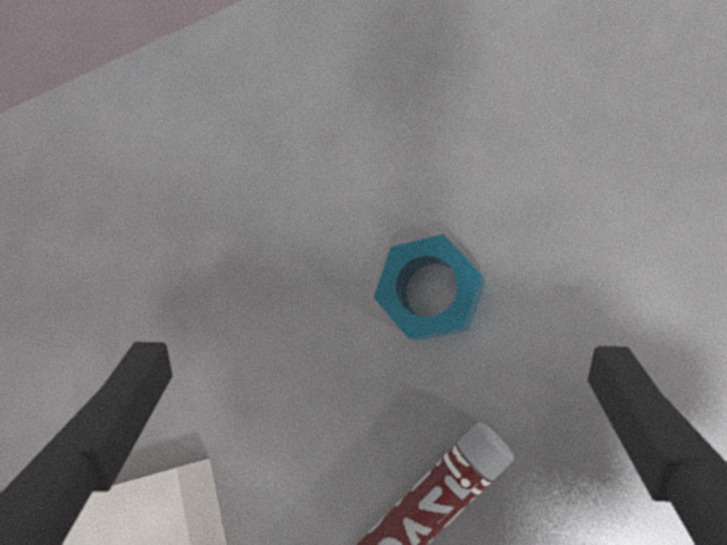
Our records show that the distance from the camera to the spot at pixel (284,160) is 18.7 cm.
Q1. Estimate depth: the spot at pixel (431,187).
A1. about 17 cm

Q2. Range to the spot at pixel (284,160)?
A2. 18.7 cm

